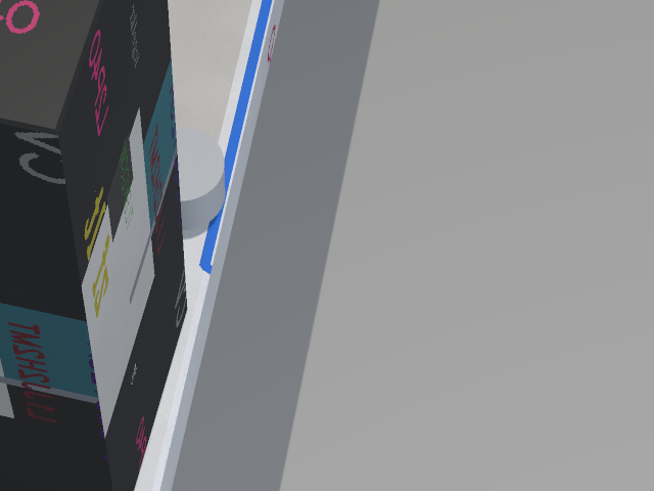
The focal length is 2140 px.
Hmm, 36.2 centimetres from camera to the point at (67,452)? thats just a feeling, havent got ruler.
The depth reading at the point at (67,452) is 55.3 centimetres.
